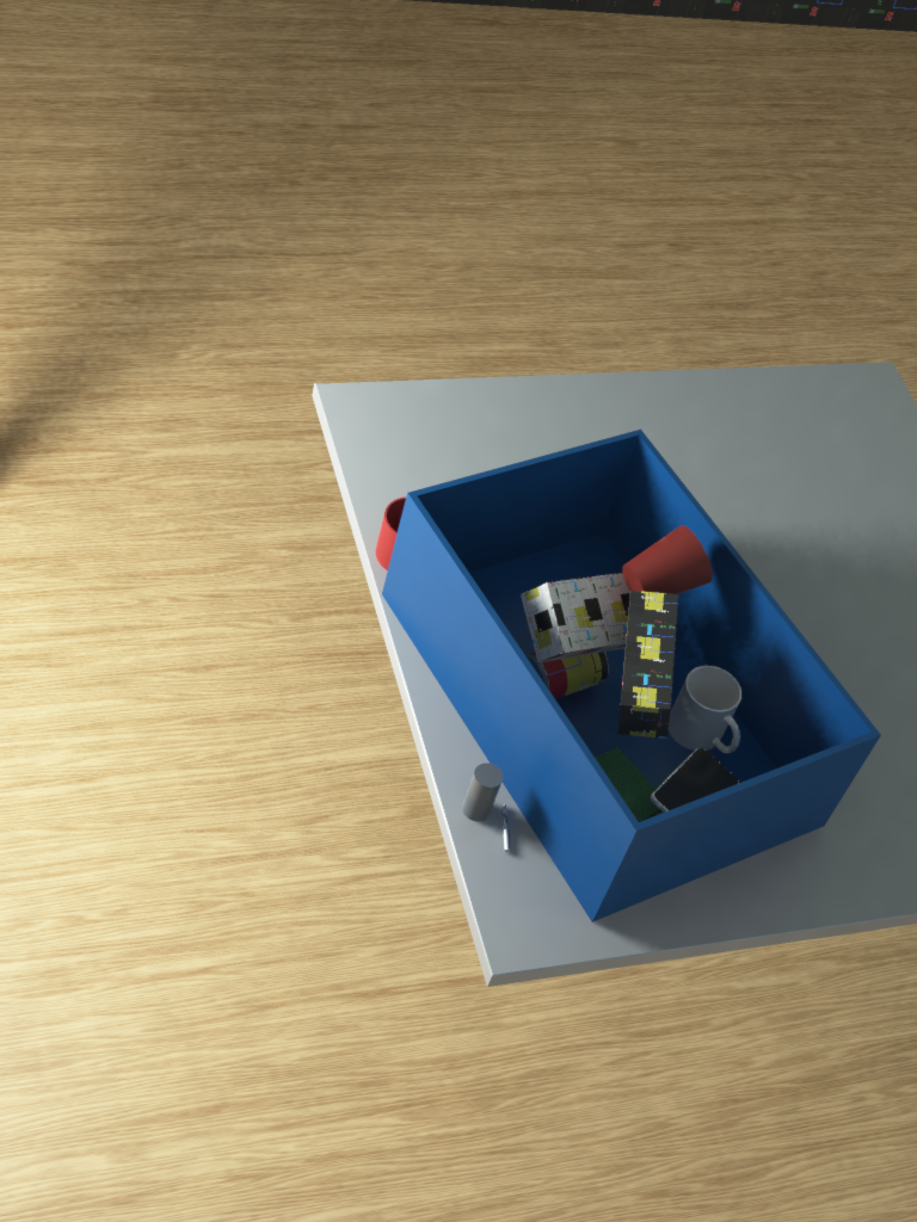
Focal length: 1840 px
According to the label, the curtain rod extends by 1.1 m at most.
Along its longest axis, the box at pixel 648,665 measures 0.2 m.
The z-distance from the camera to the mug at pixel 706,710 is 2.6 m.
